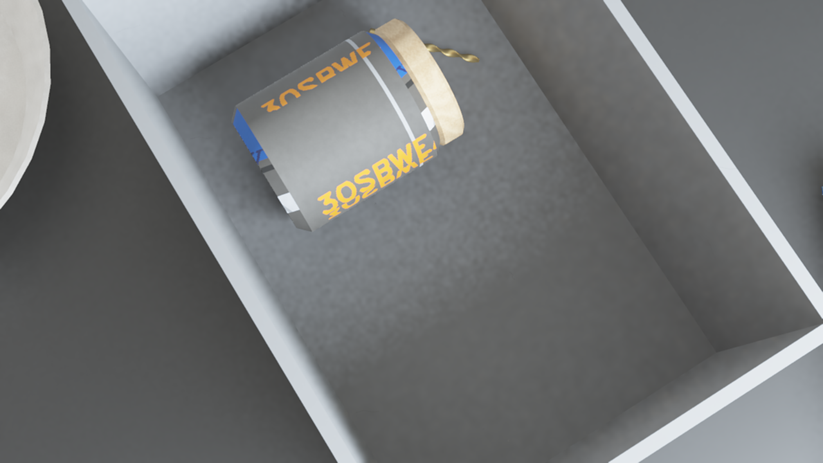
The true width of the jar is 103mm.
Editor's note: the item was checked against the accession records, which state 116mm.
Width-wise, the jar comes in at 116mm.
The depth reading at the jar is 631mm.
